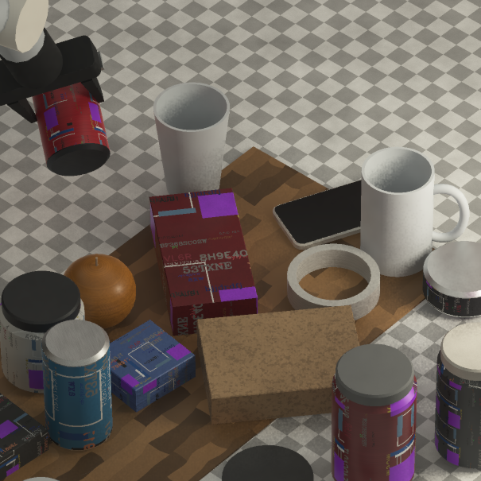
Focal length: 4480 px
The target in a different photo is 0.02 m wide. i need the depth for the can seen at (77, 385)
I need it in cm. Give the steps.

Real size ≈ 6.5 cm
Edges: (44, 386), (110, 383)
Size in pixels = √((110 − 44)² + (386 − 383)²) = 66 px
Distance from the camera = focal length × real size / size in pixels = 4480 × 6.5 / 66 = 441.2 cm
